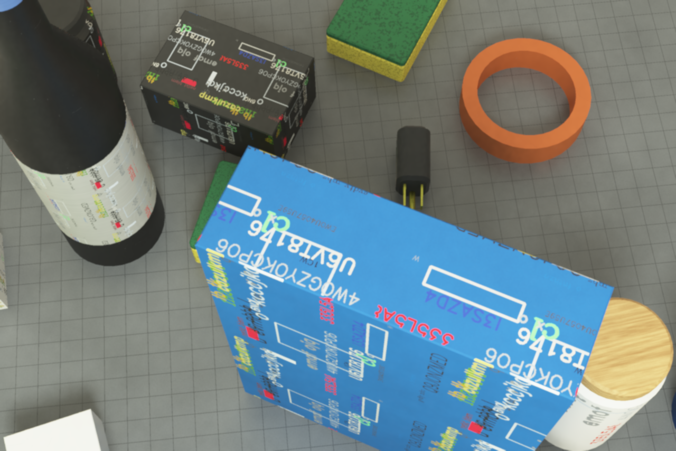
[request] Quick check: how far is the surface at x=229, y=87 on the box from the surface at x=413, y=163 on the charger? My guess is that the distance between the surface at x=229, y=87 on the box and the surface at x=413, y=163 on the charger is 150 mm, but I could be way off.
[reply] approx 147 mm
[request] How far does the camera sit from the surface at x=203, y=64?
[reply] Estimated at 767 mm.
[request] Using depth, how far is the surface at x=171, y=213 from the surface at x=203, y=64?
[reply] Roughly 115 mm in a straight line.
